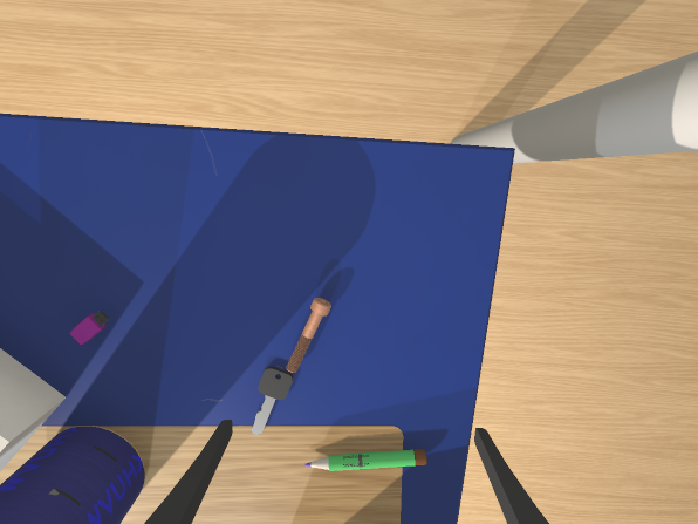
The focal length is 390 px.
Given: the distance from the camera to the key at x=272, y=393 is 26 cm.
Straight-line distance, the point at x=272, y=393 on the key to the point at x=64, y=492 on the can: 12.2 cm.
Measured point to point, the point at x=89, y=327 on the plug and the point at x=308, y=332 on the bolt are 13.9 cm apart.
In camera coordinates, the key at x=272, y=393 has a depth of 26 cm.
